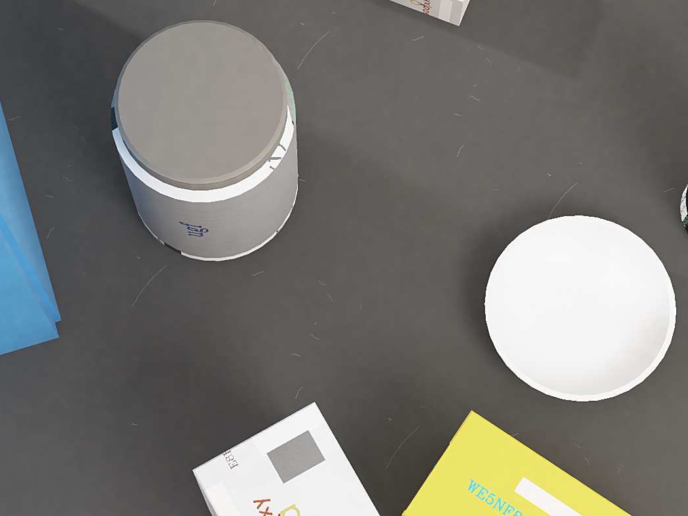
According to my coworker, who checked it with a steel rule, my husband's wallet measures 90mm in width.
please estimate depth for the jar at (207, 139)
902mm
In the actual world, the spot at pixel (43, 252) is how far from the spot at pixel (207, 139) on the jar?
164mm
